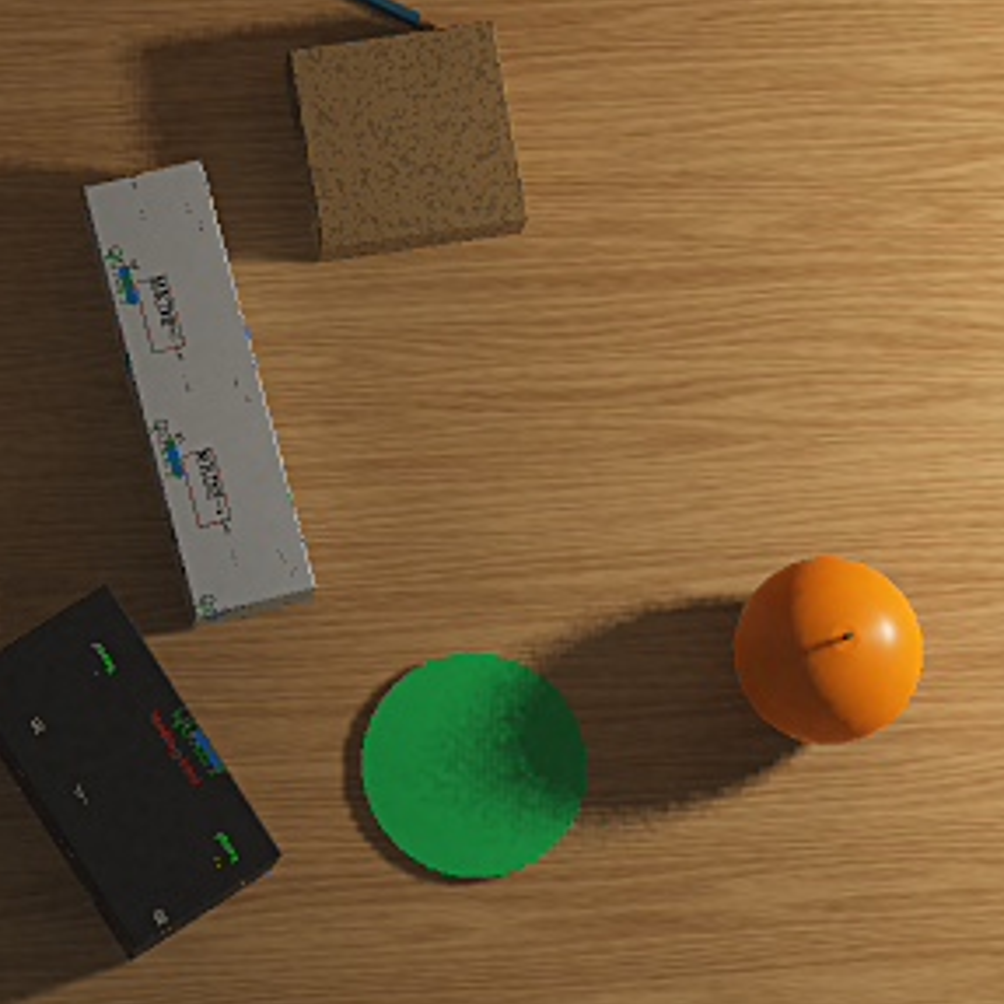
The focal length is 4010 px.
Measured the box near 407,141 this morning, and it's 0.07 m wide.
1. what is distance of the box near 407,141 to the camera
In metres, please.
1.33 m
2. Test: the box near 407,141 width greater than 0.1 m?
Nope
